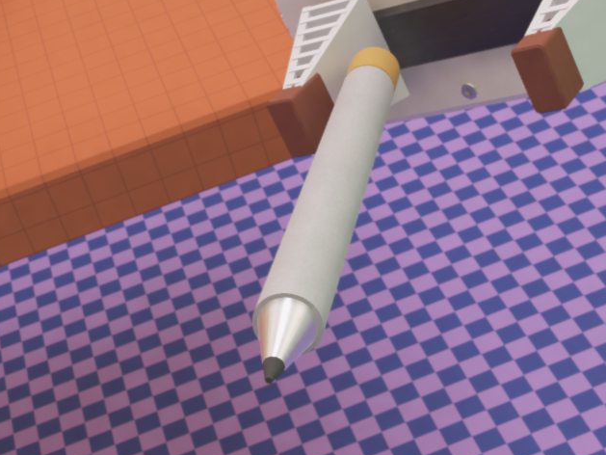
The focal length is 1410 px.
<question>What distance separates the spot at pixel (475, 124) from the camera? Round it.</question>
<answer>It's about 79 inches away.</answer>
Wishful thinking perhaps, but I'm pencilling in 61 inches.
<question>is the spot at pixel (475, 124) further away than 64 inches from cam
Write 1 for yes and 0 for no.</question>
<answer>1</answer>
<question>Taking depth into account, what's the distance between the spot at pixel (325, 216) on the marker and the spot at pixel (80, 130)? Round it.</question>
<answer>Somewhere around 11 inches.</answer>
